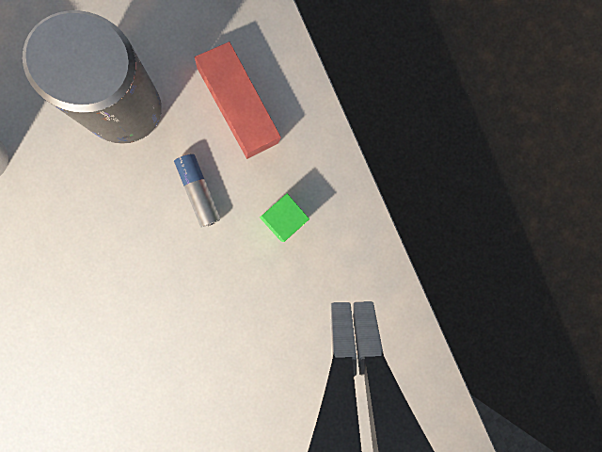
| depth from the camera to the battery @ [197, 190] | 39.3cm. |
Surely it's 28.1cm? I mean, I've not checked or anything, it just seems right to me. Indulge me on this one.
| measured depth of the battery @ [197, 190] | 39.3cm. |
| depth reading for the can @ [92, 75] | 29.7cm. |
